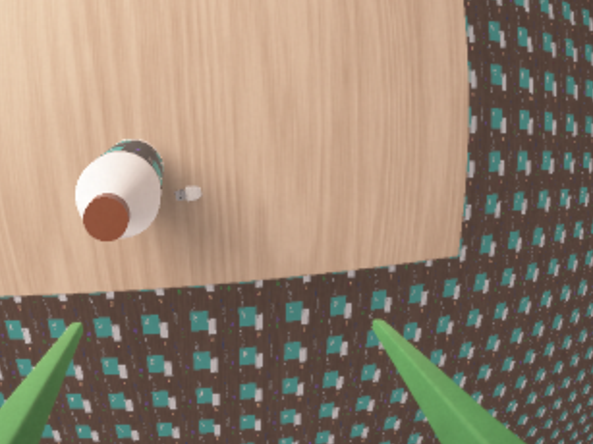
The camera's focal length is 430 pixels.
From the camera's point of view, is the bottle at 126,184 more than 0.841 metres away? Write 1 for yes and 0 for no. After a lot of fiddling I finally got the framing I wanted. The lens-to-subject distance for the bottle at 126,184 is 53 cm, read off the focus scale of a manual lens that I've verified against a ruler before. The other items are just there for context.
0.
